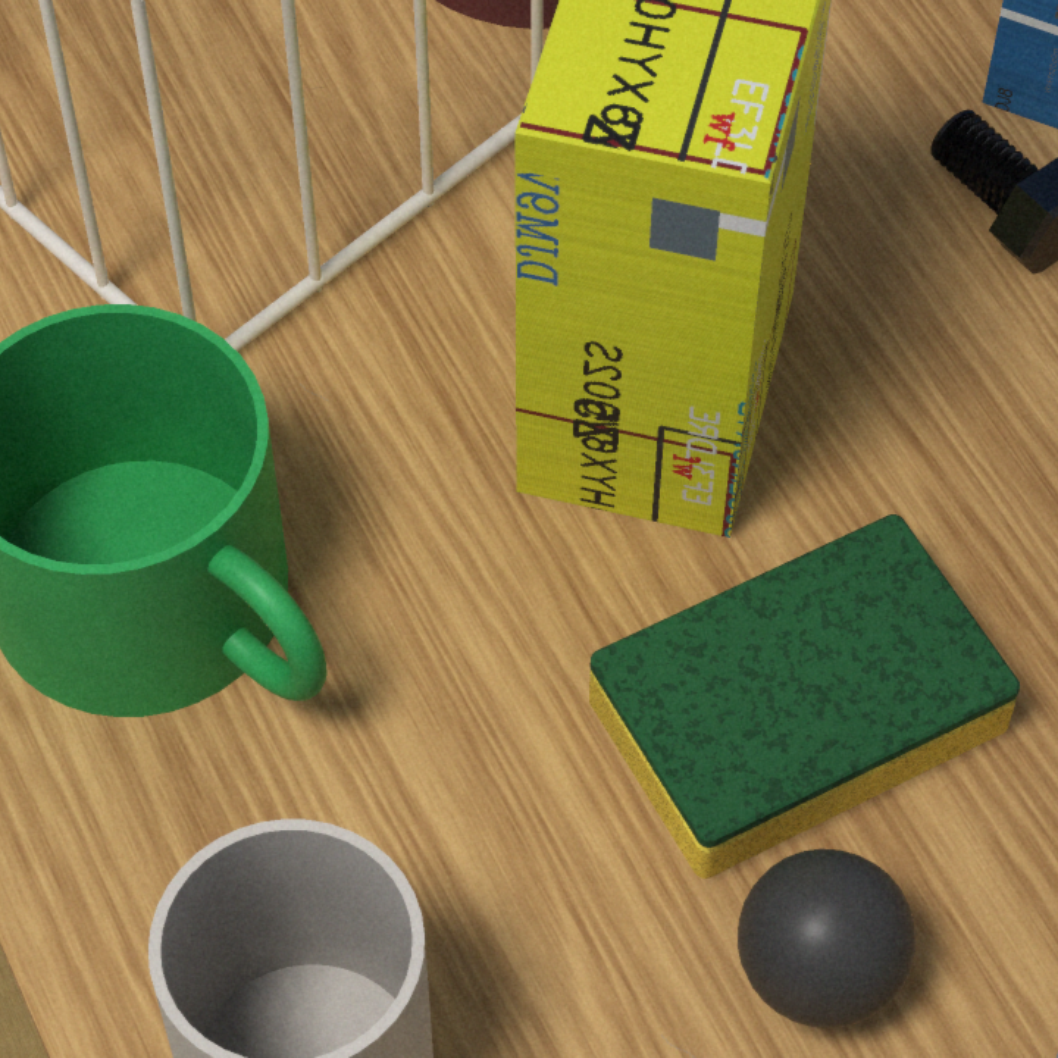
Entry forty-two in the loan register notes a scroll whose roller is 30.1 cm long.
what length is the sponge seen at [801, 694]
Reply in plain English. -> 10.6 cm.
